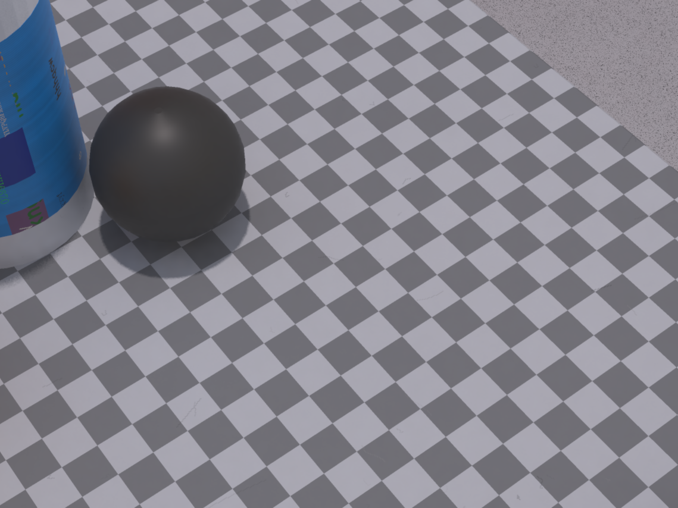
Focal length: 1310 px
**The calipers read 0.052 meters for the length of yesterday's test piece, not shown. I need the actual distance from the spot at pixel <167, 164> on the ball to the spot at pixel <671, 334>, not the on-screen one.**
0.157 meters

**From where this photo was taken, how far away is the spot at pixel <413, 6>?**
0.477 meters

